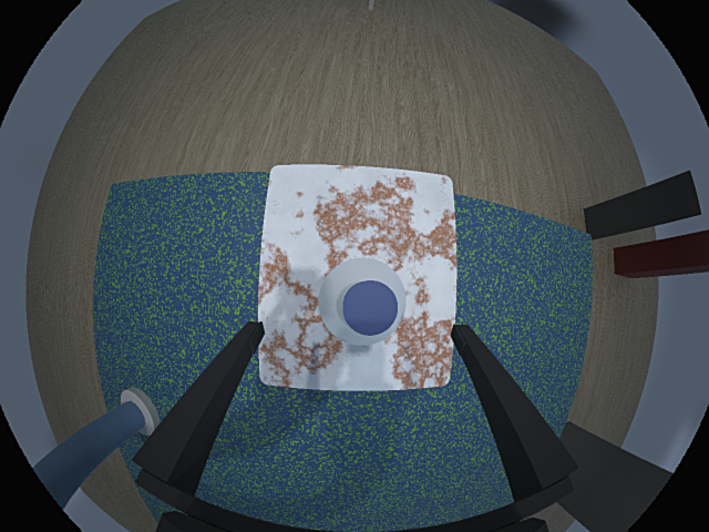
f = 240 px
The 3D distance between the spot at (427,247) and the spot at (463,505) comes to 51.2 centimetres.
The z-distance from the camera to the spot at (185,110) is 111.8 centimetres.
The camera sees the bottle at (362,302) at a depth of 12.5 centimetres.
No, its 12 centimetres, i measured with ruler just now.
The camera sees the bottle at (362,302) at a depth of 12 centimetres.
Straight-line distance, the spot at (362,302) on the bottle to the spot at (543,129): 213.2 centimetres.
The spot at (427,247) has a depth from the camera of 27.6 centimetres.
